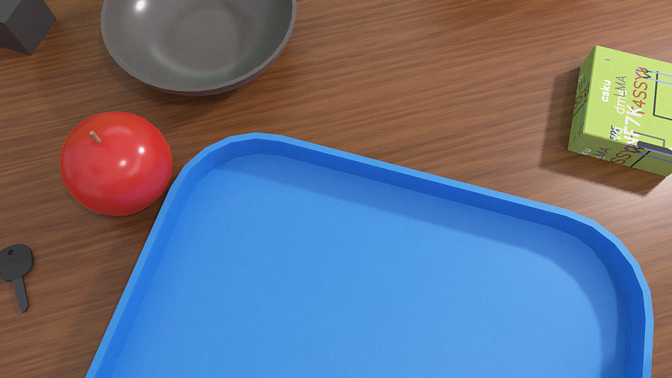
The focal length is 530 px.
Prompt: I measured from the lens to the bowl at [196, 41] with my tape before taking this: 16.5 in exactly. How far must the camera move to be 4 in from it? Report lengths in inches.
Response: It works out to 12.5 in.

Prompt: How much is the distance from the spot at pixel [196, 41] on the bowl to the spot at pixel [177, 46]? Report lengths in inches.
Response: I get 0.6 in.

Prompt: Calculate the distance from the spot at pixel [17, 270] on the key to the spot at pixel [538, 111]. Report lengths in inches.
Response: I get 15 in.

